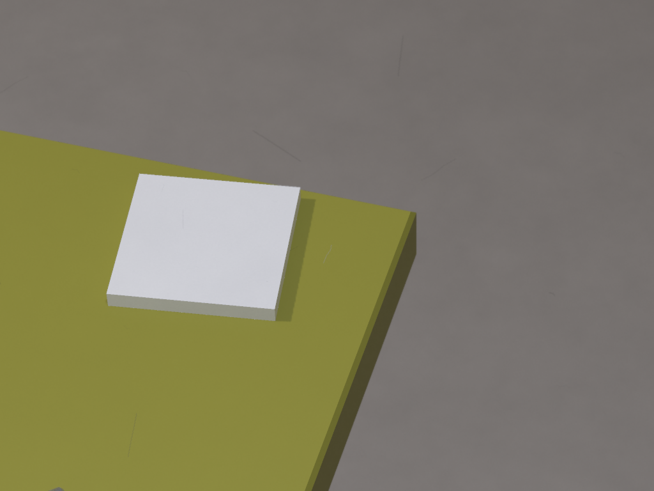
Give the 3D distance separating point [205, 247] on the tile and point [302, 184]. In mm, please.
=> 929
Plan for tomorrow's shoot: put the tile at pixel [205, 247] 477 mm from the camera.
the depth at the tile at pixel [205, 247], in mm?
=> 1001
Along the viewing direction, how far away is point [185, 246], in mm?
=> 1002
